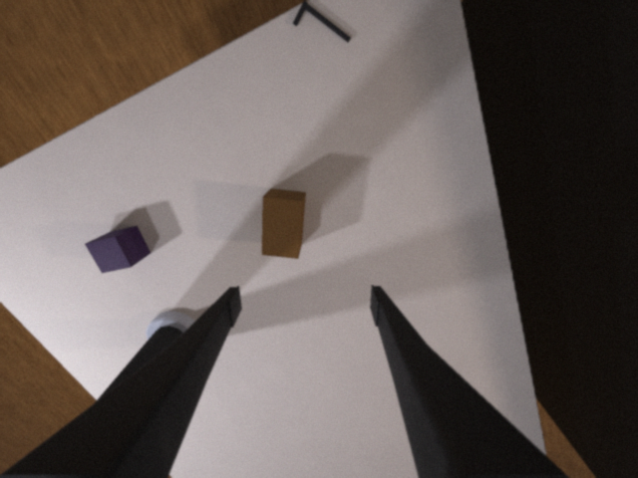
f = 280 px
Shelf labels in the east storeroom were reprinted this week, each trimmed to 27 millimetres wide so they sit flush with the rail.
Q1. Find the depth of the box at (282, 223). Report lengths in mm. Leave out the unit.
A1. 359

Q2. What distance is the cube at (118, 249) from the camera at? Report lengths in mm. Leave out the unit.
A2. 385

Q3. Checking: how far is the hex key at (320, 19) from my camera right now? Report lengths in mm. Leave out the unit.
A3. 312

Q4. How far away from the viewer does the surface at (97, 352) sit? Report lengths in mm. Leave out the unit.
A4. 524

